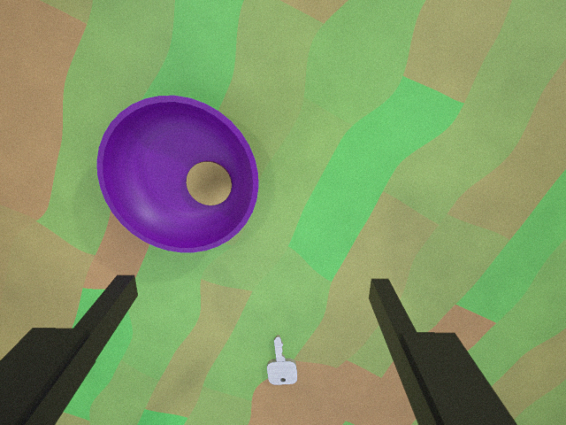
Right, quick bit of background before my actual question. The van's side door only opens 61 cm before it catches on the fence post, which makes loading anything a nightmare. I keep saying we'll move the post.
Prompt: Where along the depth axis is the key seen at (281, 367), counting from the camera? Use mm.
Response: 243 millimetres

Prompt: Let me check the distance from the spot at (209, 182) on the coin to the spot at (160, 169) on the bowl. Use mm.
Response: 29 millimetres

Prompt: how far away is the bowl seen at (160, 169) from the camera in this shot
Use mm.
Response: 192 millimetres

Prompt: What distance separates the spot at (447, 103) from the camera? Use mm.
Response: 180 millimetres

